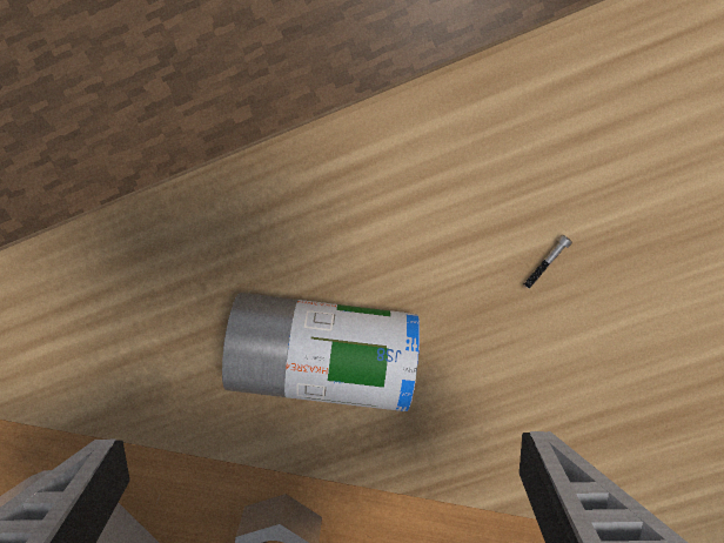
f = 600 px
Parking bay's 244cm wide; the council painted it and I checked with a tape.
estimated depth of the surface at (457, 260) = 20.8cm
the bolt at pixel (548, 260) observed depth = 20.3cm
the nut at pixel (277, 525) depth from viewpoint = 22.8cm
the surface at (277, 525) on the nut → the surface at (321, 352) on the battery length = 8.5cm
